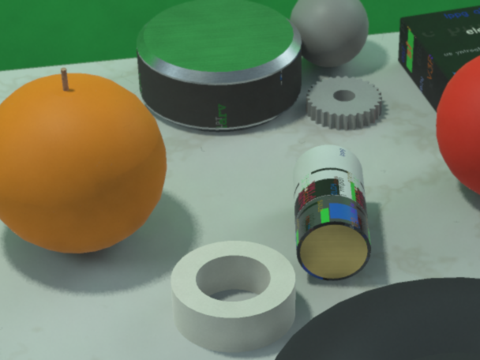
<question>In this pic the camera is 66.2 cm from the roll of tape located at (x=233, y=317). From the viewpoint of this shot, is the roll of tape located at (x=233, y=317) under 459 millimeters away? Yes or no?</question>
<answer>no</answer>
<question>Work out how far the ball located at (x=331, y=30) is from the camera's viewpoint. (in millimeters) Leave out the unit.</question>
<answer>841</answer>
